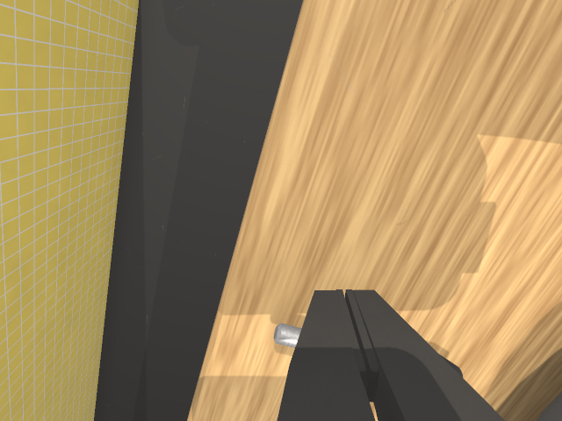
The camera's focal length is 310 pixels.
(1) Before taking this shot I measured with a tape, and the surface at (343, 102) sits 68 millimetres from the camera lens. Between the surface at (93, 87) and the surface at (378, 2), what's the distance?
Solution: 497 millimetres
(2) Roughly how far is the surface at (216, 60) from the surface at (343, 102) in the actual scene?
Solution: 541 millimetres
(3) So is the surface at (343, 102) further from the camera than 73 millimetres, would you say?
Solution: no
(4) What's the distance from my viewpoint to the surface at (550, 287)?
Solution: 88 millimetres
